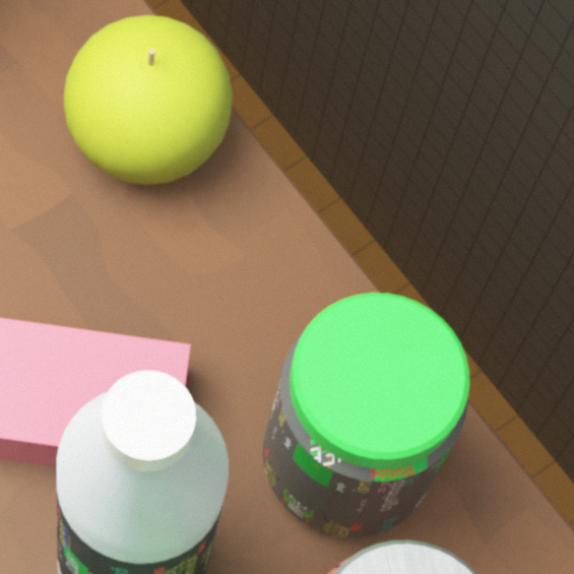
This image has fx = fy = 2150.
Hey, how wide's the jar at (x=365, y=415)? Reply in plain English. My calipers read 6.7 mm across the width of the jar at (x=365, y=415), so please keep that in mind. Roughly 6.7 centimetres. The 6.7 mm figure must have the wrong number or unit.
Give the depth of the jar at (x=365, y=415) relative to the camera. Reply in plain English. Estimated at 77.3 centimetres.
